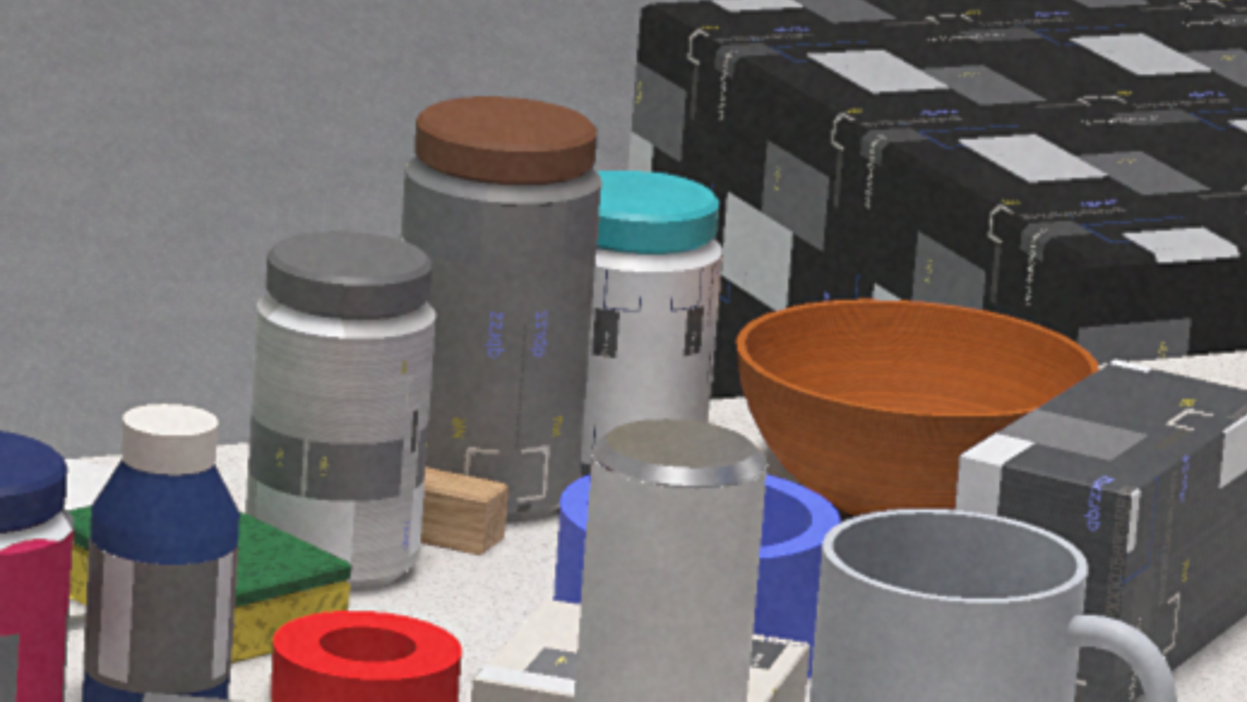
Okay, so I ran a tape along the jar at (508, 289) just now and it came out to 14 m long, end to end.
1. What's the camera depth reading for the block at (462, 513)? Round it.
207 centimetres
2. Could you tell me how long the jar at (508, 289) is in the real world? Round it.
Roughly 14 centimetres. The 14 m figure must have the wrong number or unit.
